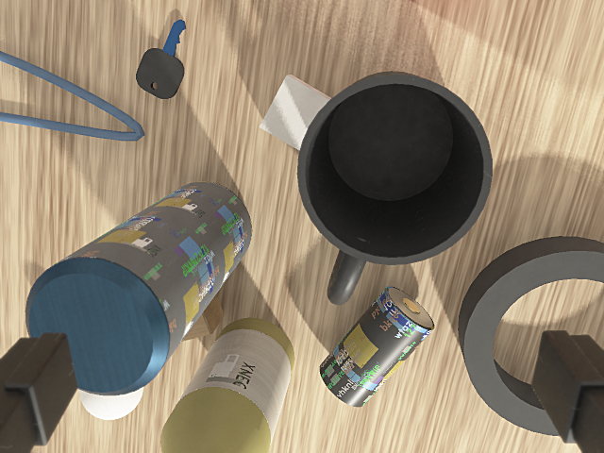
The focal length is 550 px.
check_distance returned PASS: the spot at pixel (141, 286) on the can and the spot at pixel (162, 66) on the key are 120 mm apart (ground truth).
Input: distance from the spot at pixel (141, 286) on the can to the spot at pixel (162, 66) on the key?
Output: 120 mm
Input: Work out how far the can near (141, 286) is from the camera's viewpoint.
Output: 147 mm
